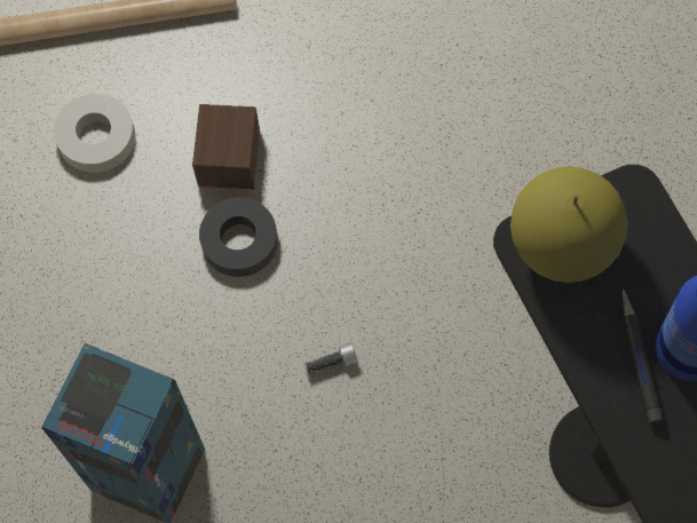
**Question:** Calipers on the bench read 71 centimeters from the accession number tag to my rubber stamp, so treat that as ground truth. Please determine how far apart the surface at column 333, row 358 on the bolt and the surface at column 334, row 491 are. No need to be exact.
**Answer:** 11 centimeters

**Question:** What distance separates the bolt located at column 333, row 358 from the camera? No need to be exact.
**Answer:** 131 centimeters

